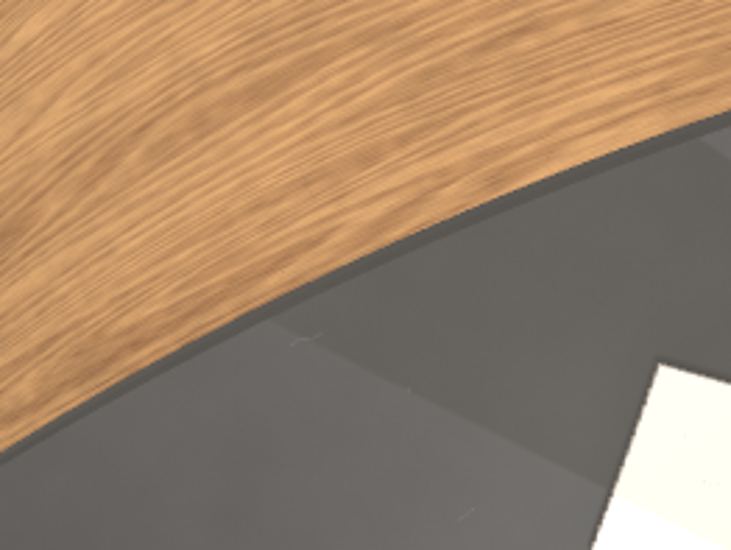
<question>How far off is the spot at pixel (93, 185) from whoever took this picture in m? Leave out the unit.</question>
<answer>0.993</answer>
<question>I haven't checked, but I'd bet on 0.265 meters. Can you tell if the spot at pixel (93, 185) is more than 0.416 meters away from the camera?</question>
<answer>yes</answer>
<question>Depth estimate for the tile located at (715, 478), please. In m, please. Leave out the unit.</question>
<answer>0.171</answer>
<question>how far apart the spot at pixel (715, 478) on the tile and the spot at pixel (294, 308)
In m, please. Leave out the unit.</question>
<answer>0.121</answer>
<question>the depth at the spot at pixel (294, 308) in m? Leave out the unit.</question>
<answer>0.186</answer>
